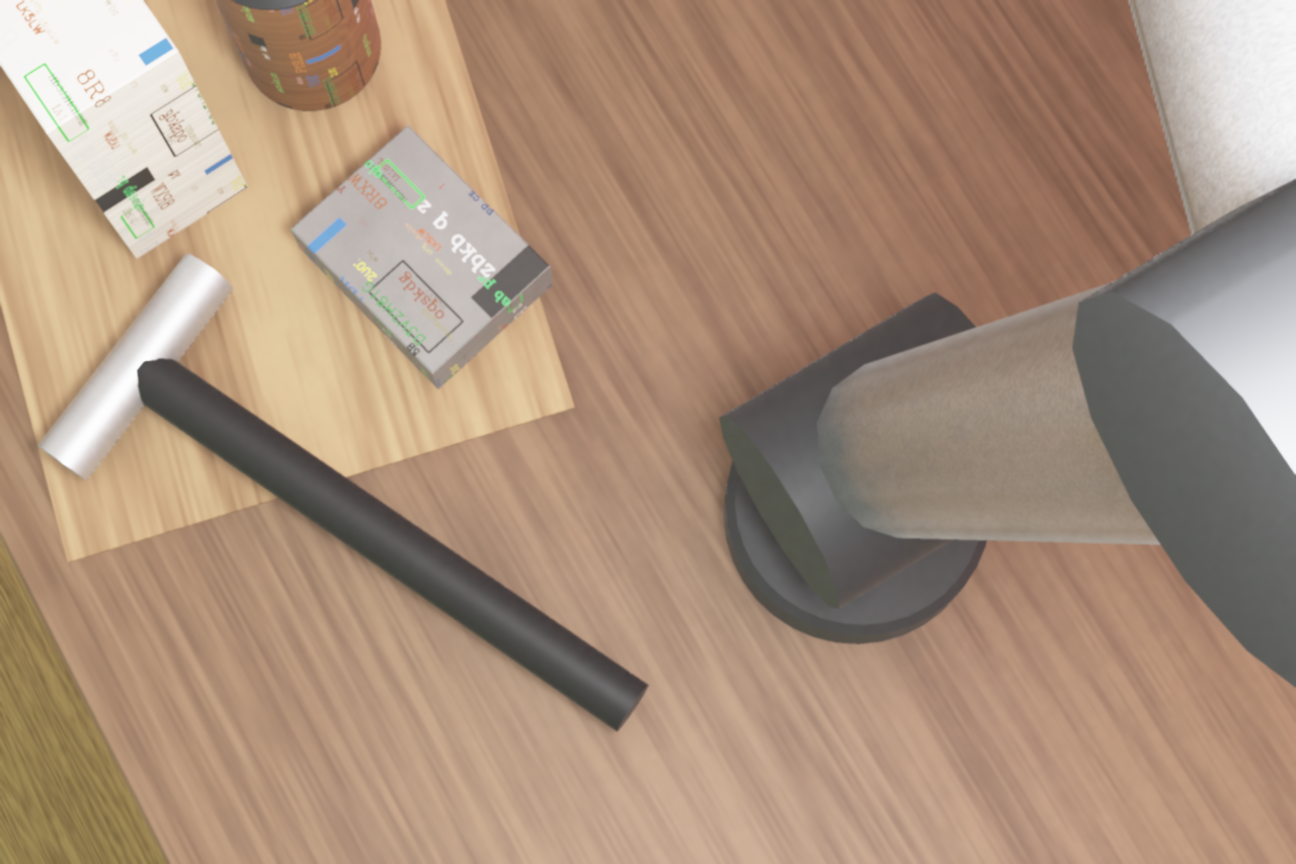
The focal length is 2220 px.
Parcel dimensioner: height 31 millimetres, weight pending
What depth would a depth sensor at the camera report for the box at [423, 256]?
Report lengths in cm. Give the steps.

Real span ≈ 10.0 cm
Edge pixels: (347, 178), (499, 333)
Apparent span = √((499 - 347)² + (333 - 178)²) = 217 px
Depth = focal length × real span / apparent span = 2220 × 10.0 / 217 = 102.3 cm
